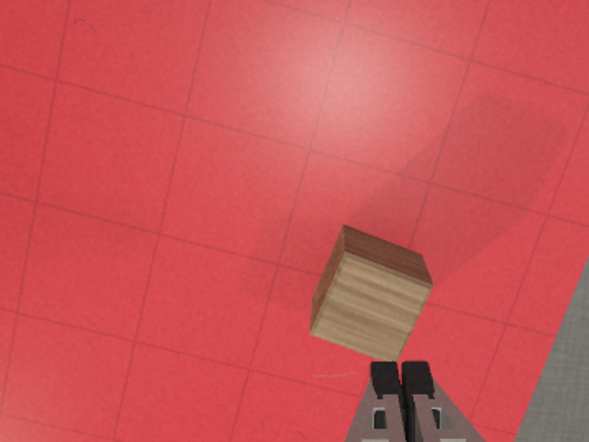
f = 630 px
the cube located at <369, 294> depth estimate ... 218 mm
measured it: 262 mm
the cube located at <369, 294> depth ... 262 mm
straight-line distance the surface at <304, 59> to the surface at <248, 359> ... 148 mm
